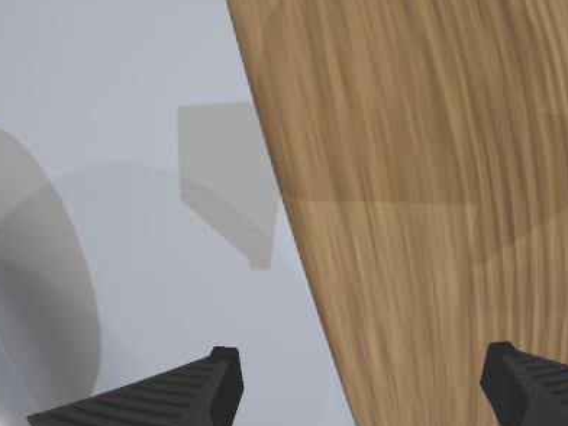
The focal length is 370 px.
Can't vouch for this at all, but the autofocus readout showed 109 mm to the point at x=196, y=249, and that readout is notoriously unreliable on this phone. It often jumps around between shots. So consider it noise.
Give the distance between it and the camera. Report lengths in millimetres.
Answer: 143 mm
